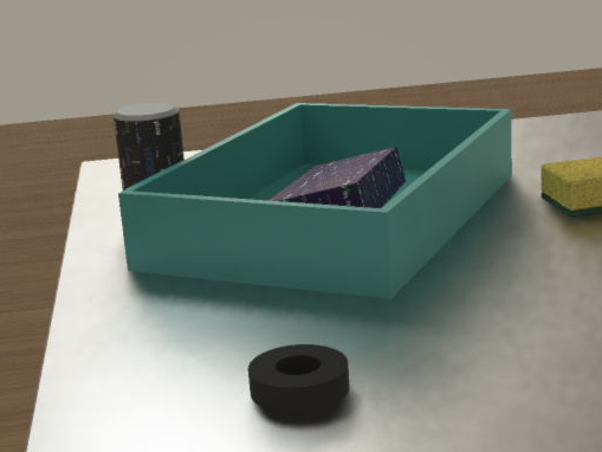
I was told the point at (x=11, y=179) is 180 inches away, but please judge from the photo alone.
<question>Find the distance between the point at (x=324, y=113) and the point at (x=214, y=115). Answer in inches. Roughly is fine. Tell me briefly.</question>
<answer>roughly 168 inches</answer>
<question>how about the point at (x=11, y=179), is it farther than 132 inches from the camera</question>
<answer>Yes</answer>
